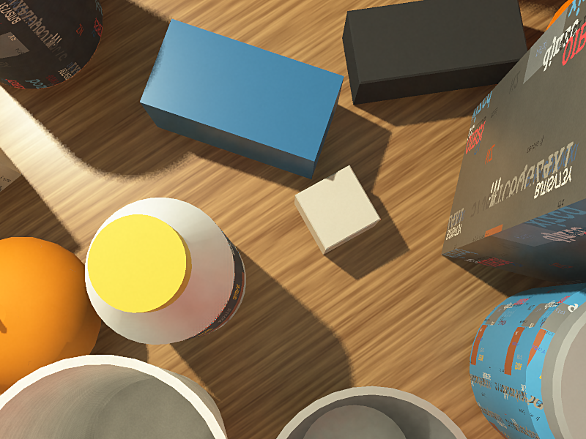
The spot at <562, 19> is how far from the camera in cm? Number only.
23.9

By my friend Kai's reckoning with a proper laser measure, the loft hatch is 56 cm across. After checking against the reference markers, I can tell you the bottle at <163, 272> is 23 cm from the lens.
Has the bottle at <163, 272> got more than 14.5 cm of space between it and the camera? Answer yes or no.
Yes

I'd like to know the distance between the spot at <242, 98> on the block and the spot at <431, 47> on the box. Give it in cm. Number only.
8.8

